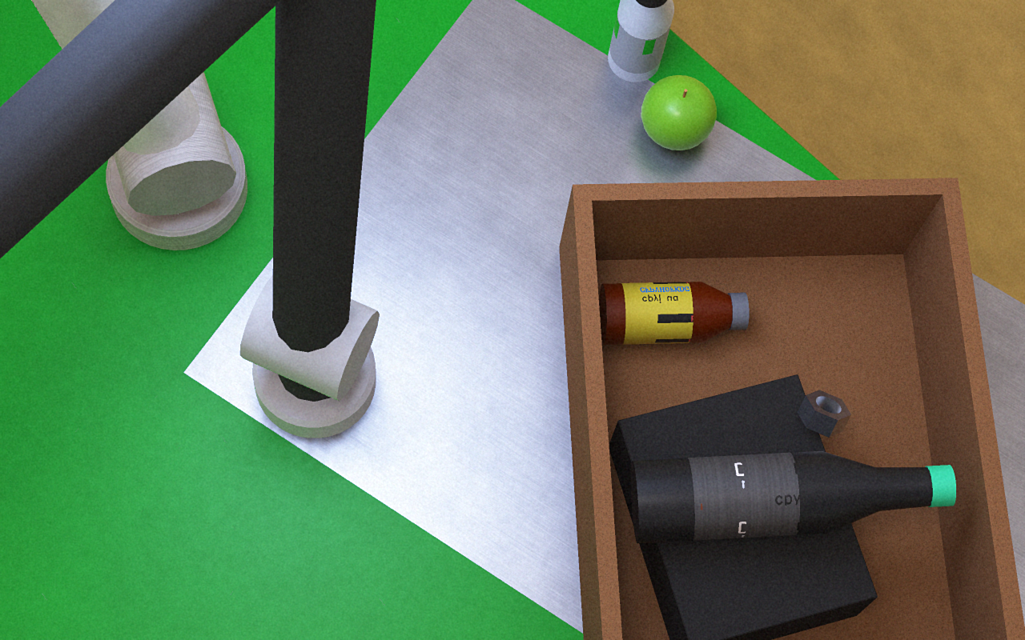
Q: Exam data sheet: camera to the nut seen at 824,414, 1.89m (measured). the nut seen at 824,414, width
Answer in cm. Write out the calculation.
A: Distance = 189.0 cm (as stated)
Endpoints: (802, 404), (846, 423)
Size in the image = √((846 − 802)² + (423 − 404)²) = 48 px
Focal length ≈ 1840 px
Actual size = distance × size in the image ÷ focal length = 189.0 × 48 ÷ 1840 = 4.9 cm
